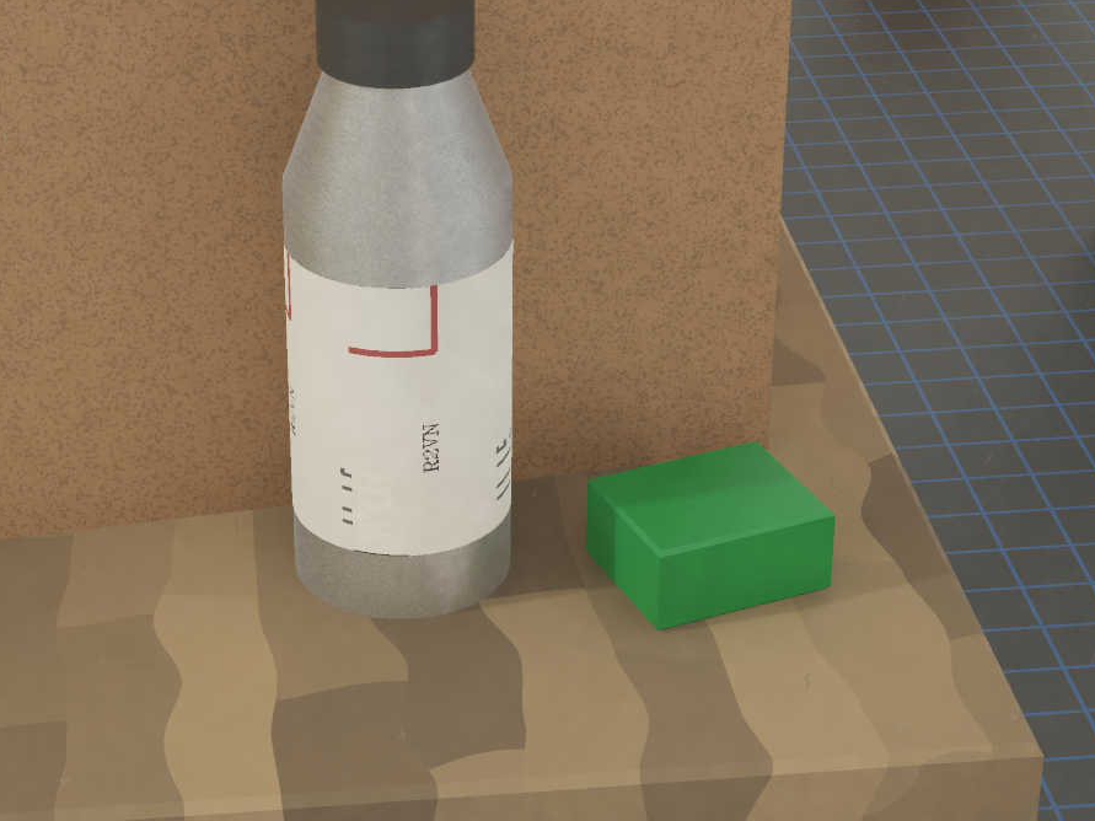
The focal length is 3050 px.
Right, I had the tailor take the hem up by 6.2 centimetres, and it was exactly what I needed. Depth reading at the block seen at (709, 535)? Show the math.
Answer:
Actual size ≈ 4.7 cm
Opposite edges: (597, 562), (823, 505)
Size in pixels = √((823 - 597)² + (562 - 505)²) = 233 px
Distance = focal length × actual size / size in pixels = 3050 × 4.7 / 233 = 61.5 cm
